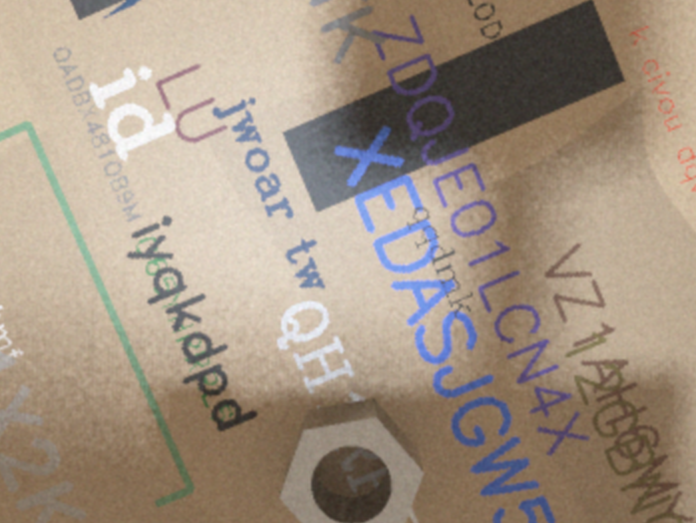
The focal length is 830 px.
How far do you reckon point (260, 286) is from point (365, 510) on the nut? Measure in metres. 0.065 m
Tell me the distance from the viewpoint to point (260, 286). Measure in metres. 0.223 m
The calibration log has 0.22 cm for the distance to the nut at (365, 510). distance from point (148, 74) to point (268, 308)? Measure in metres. 0.07 m
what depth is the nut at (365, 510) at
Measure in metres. That 0.22 cm doesn't fit this picture. I'd estimate 0.22 m.
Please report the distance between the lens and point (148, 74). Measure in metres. 0.216 m
